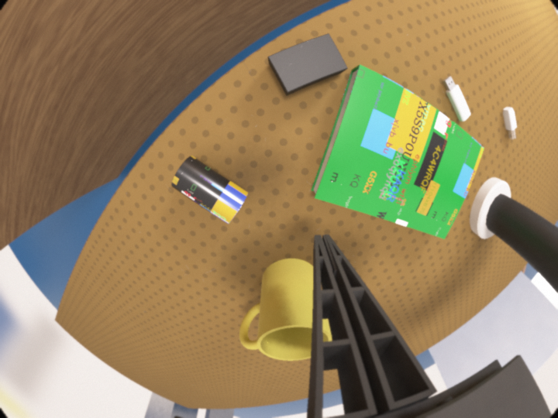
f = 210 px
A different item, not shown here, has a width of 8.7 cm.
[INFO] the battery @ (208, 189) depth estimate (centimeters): 16.4
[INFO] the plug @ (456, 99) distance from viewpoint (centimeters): 14.7
